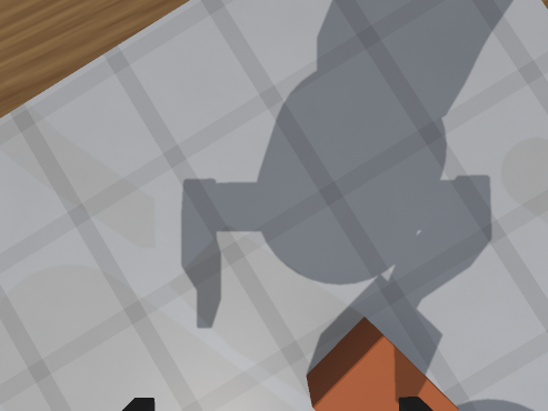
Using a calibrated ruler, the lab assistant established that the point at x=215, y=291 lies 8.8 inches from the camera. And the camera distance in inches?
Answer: That's 8.8 inches.
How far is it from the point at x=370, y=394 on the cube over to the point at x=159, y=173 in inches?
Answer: Straight line: 5.7 inches.
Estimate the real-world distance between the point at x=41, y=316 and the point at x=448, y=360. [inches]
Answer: I get 8.2 inches.
